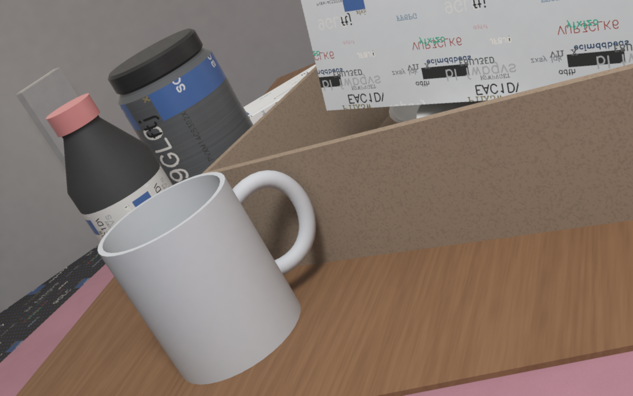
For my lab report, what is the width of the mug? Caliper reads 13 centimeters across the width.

13 centimeters.

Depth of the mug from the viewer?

~51.1 centimeters.

